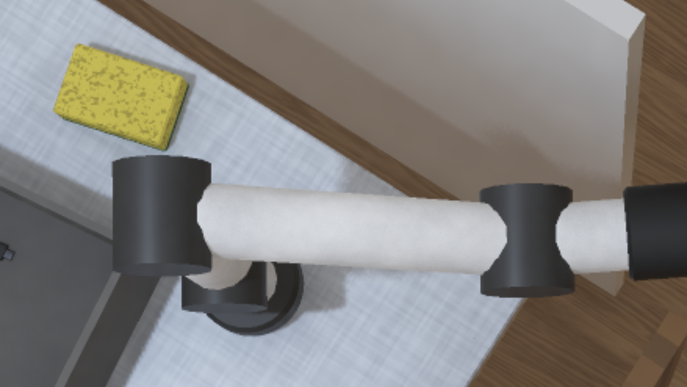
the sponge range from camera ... 1.8 meters
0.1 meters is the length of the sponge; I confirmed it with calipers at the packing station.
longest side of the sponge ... 0.1 meters
